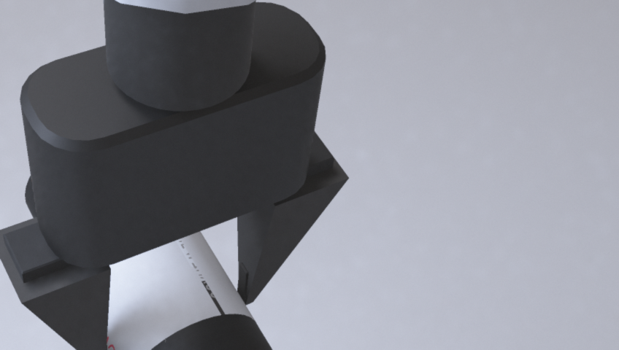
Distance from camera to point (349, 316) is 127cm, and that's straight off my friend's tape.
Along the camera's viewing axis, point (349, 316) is 127cm out.
